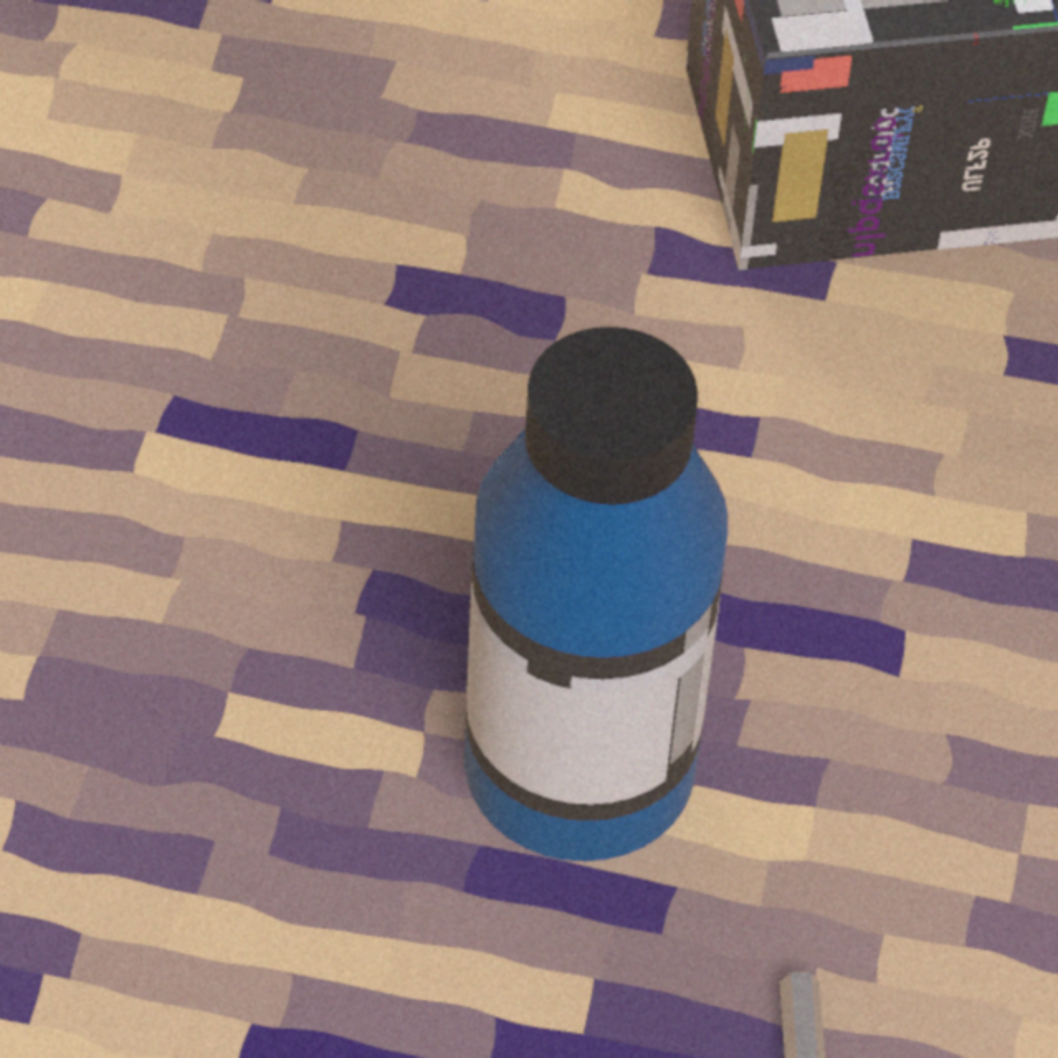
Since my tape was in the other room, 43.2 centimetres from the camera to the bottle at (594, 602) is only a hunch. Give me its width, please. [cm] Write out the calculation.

Depth: about 66.4 cm
Edge pixels: (472, 579), (718, 608)
Size in pixels = sqrt((718 - 472)^2 + (608 - 579)^2) = 248 px
Focal length: about 3620 px
True size = depth * size in pixels / focal length = 66.4 * 248 / 3620 = 4.5 cm
